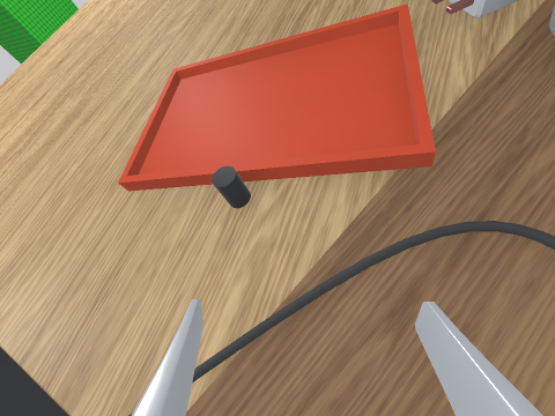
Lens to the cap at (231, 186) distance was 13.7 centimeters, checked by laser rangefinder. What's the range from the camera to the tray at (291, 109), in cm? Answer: 17.7
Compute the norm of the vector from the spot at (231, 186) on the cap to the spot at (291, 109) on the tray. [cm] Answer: 7.2
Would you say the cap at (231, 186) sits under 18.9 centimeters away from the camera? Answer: Yes.
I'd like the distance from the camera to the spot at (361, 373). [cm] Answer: 10
